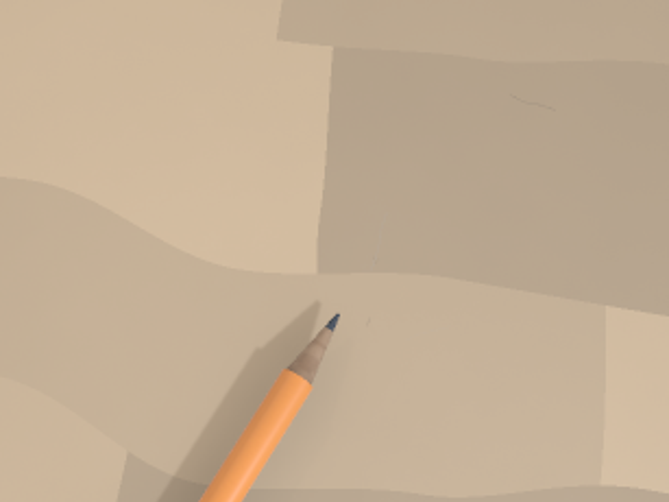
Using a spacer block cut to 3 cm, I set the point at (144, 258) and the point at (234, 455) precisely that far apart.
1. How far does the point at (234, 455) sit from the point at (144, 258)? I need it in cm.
3 centimetres
